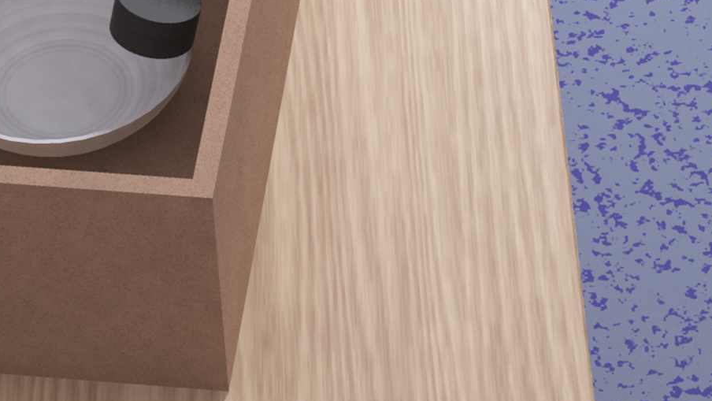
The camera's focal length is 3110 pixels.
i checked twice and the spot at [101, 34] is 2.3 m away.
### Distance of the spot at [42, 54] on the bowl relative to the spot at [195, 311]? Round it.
About 0.3 m

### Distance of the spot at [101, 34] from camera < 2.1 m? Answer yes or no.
No

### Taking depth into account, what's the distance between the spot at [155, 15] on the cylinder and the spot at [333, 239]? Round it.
About 0.2 m

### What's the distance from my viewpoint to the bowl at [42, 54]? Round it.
About 2.3 m

